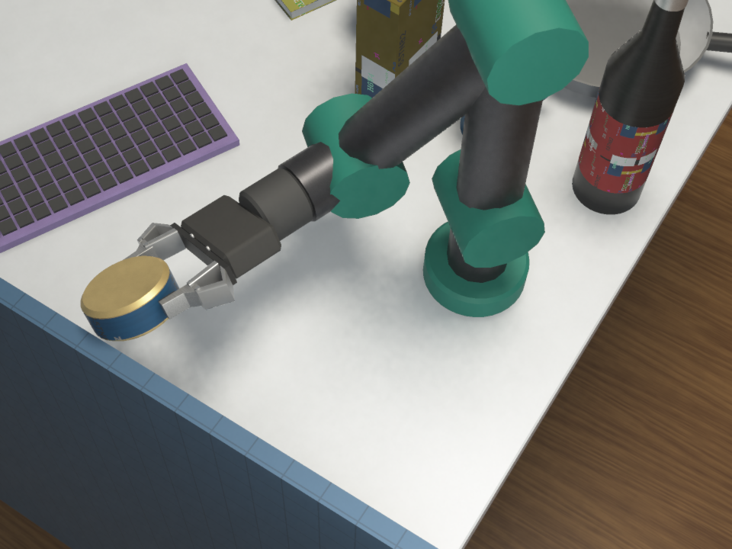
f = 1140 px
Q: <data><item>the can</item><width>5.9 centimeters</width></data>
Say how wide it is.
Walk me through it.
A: Physical size = 5.9 cm (as stated)
No estimate is needed, so the answer is 5.9 cm.
